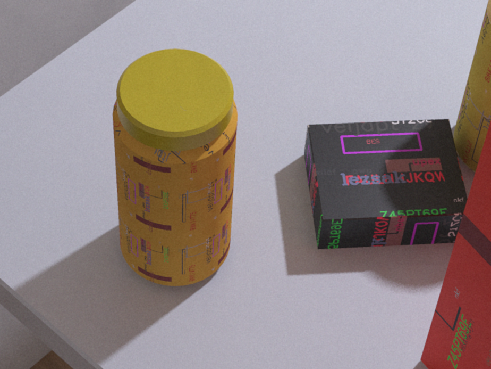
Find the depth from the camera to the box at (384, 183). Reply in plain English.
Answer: I'd say 784 mm.
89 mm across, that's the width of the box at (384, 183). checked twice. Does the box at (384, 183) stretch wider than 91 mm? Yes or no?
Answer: No
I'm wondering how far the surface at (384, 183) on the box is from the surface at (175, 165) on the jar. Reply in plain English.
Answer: Straight line: 157 mm.
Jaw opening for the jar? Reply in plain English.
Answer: 62 mm wide.
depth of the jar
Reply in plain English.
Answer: The camera is 653 mm from the jar.
